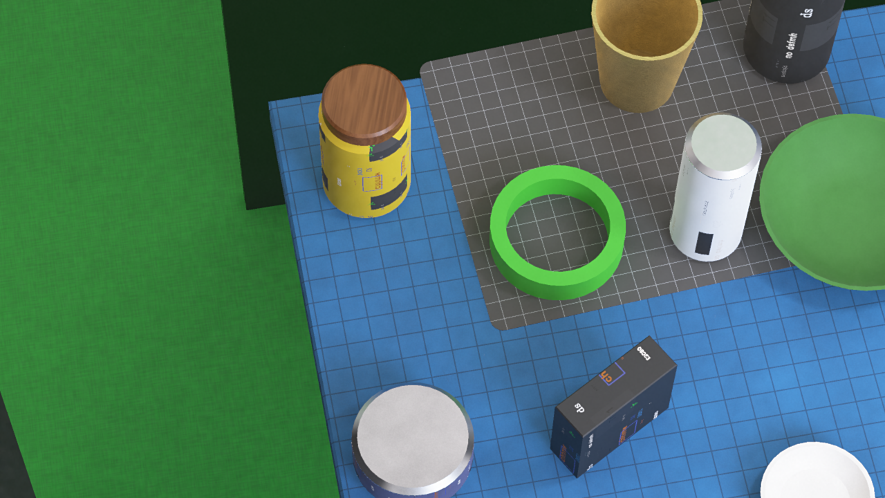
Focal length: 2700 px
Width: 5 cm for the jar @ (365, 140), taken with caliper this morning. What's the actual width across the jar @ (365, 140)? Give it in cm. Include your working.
Physical span = 5.0 cm (given)
Answer: 5.0 cm
